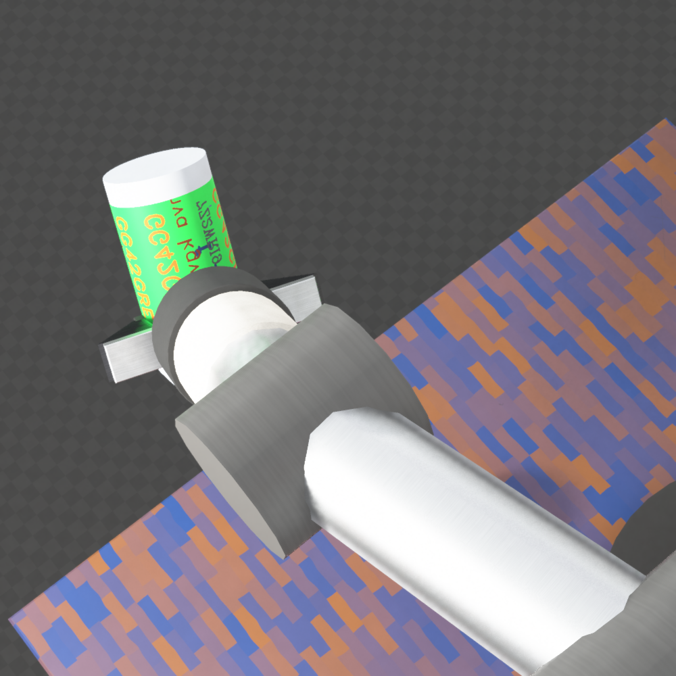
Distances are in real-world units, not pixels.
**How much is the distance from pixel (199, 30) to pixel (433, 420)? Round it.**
About 105 centimeters.

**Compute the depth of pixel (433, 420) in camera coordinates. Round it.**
About 135 centimeters from the camera.

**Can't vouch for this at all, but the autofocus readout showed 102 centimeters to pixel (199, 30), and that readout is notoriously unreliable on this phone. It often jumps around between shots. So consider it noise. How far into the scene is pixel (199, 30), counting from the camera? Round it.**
Roughly 226 centimeters from the viewpoint.

